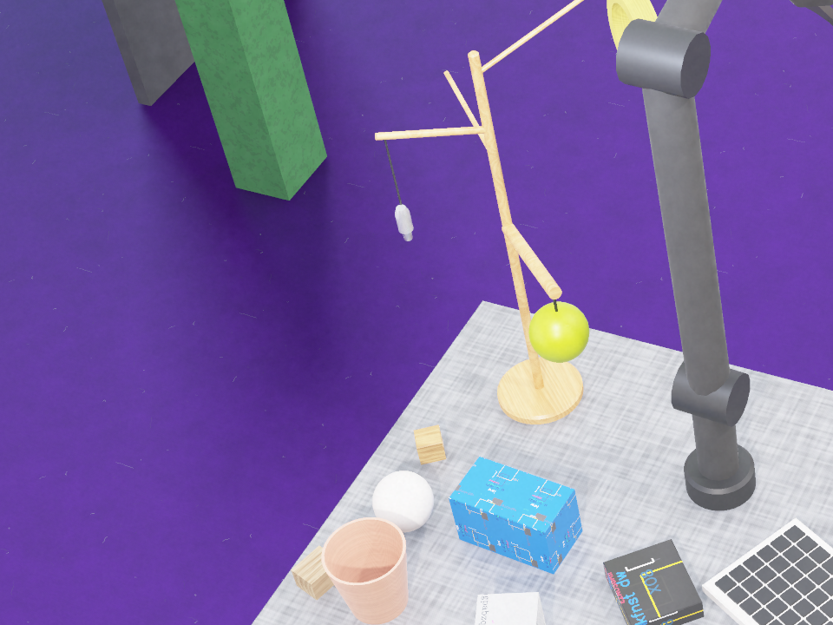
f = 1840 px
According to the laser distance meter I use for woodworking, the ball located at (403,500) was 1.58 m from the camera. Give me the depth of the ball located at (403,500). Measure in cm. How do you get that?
Depth = 158.0 cm (as stated)
No estimate is needed, so the answer is 158.0 cm.
